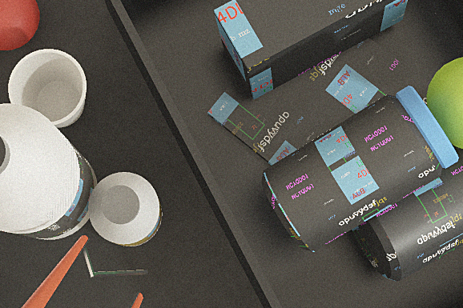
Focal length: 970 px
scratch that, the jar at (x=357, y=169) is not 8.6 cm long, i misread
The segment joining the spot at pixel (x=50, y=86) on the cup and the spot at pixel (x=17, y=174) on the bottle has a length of 29.6 cm.
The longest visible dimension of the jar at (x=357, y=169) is 14.2 cm.
